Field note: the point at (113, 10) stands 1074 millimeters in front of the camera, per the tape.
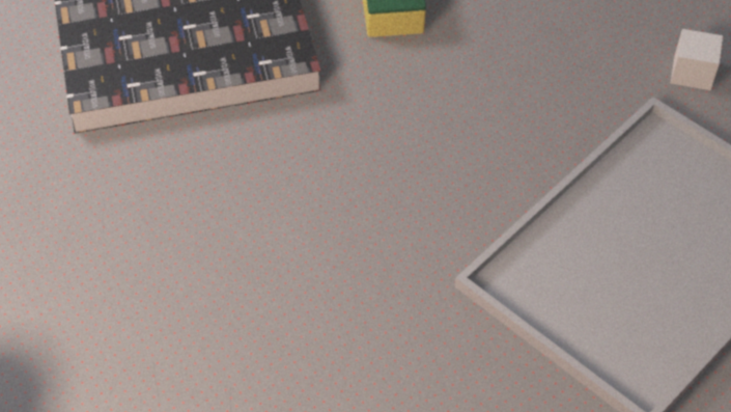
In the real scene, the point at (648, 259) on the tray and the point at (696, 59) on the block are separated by 176 millimeters, point to point.
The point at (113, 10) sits 1074 millimeters from the camera.
